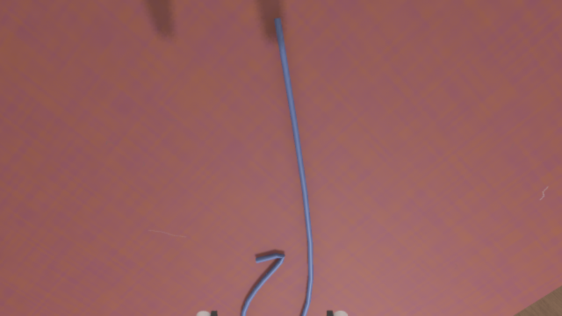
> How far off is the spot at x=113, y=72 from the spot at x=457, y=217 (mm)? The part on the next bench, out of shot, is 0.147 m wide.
213 mm or so.
